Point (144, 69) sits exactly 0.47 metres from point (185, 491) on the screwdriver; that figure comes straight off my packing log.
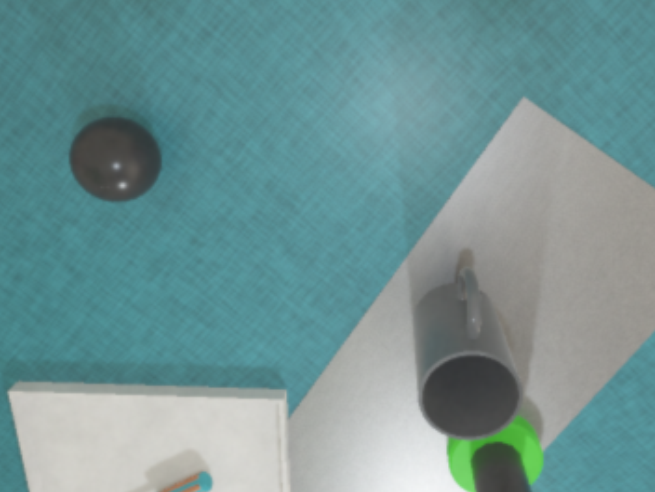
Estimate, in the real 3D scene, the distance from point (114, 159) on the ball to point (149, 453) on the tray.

0.378 metres.

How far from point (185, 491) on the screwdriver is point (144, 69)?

0.47 metres.

